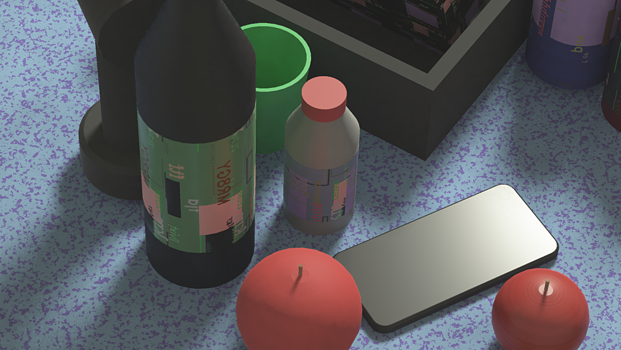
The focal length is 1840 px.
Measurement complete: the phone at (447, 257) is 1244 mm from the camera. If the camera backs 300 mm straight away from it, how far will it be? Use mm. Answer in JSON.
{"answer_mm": 1544}
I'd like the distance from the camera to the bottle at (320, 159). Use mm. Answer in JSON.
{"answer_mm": 1203}
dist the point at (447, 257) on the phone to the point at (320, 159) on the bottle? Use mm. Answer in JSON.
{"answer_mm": 115}
